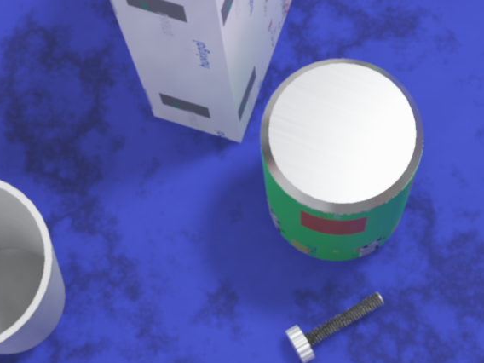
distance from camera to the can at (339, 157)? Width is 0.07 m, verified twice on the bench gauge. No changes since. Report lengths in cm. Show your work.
Actual size ≈ 7.0 cm (as stated)
Edges: (262, 159), (419, 159)
Apparent size = 419 - 262 = 157 px
Focal length ≈ 1160 px
Depth = focal length · actual size / apparent size = 1160 · 7.0 / 157 = 51.7 cm
